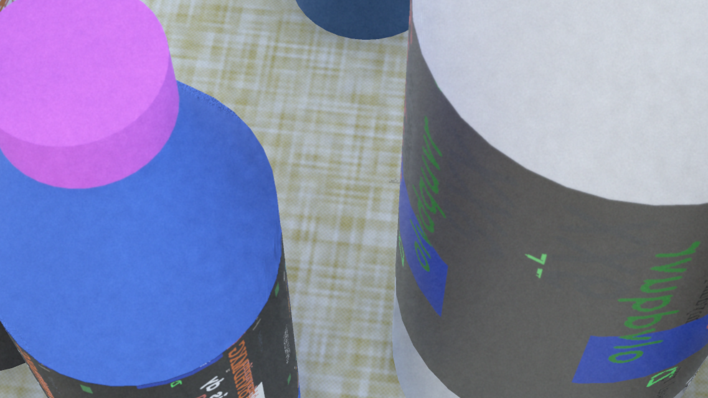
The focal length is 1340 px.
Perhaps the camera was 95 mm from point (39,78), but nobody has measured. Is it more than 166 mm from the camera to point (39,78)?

yes

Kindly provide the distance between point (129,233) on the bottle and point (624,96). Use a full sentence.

Between point (129,233) on the bottle and point (624,96), the distance is 85 mm.

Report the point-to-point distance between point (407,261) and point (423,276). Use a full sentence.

Point (407,261) and point (423,276) are 10 mm apart.

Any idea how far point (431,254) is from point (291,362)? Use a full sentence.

From point (431,254) to point (291,362) it is 59 mm.

